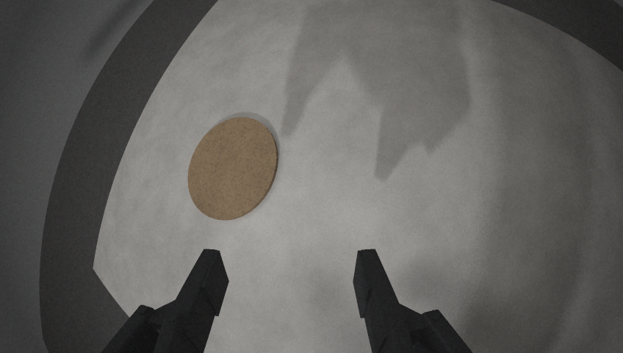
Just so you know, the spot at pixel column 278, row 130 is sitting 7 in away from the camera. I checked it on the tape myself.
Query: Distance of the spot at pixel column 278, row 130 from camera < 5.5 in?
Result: No
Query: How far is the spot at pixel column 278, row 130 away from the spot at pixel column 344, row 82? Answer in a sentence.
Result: As the crow flies, the spot at pixel column 278, row 130 to the spot at pixel column 344, row 82 is 2.5 in.
